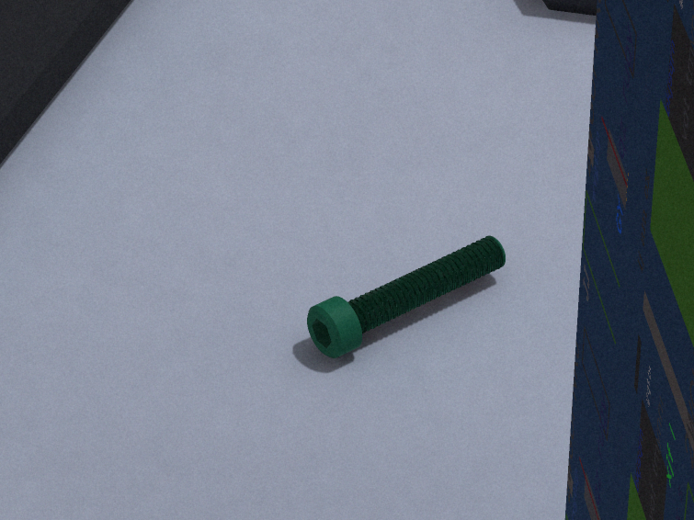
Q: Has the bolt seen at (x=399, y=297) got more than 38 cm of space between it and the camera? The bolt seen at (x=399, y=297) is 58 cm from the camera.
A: Yes
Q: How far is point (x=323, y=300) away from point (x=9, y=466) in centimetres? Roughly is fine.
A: I get 8 cm.
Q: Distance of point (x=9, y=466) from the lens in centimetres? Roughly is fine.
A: The camera is 55 cm from point (x=9, y=466).
